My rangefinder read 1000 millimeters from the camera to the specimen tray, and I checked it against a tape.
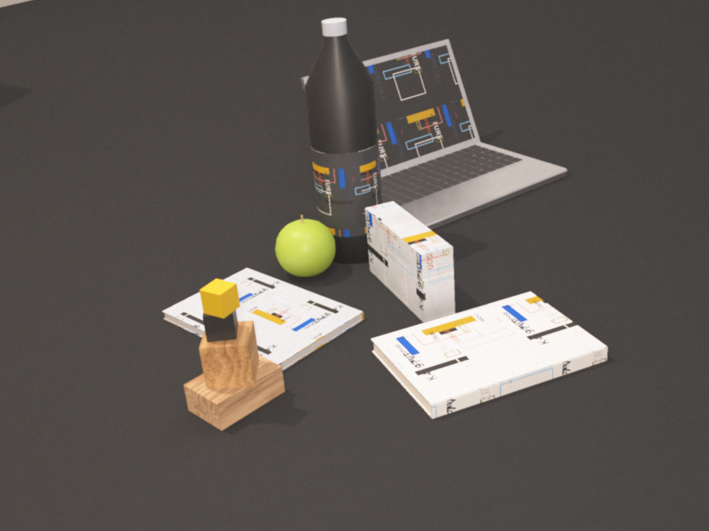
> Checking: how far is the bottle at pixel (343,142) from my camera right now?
1102 millimeters.
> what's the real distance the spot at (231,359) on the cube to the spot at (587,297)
440 millimeters.
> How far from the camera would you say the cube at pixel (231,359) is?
863 millimeters.
